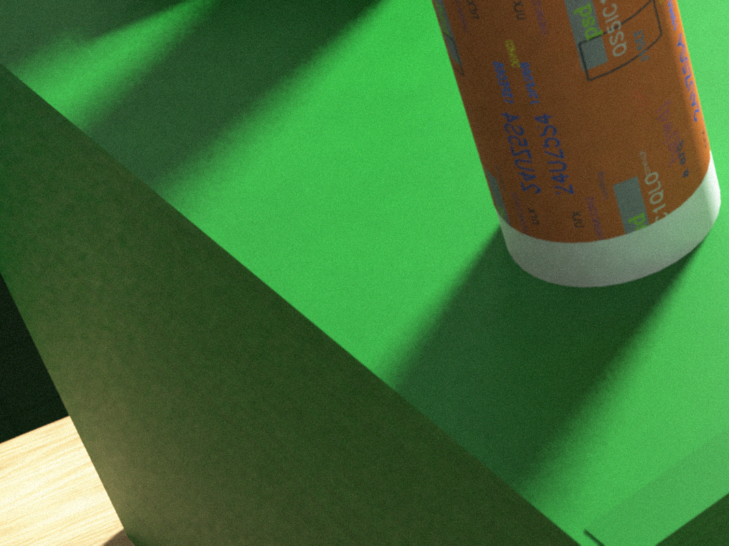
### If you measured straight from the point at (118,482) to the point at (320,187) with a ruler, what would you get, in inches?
about 15.6 inches

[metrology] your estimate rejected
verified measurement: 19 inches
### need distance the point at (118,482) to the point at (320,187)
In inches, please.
19 inches

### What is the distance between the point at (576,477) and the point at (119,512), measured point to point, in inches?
about 26.7 inches

